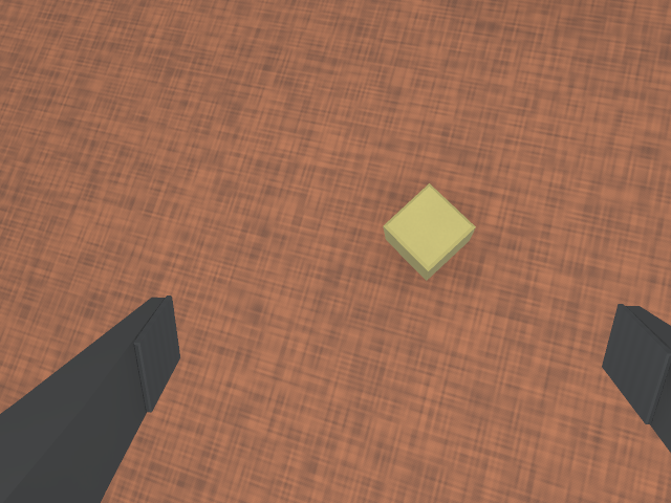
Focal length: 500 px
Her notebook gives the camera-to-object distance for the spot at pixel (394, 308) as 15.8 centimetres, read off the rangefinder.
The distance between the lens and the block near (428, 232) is 14.3 centimetres.
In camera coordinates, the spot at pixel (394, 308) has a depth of 15.8 centimetres.
